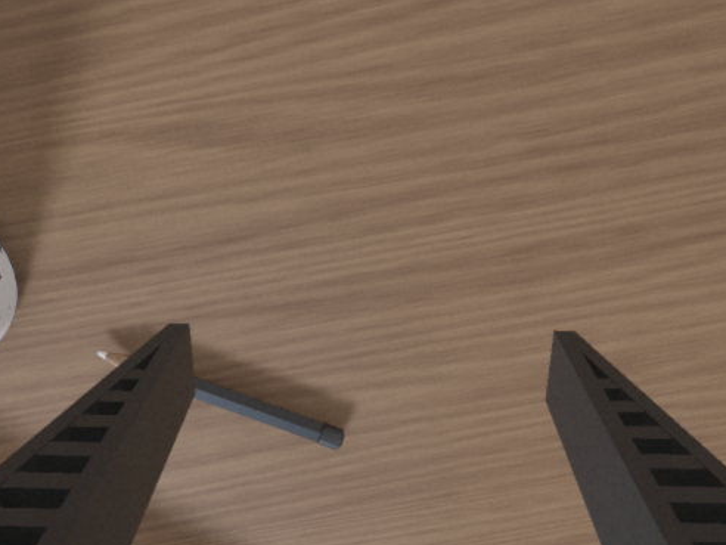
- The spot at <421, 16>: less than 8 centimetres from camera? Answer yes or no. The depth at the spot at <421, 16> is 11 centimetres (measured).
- No.
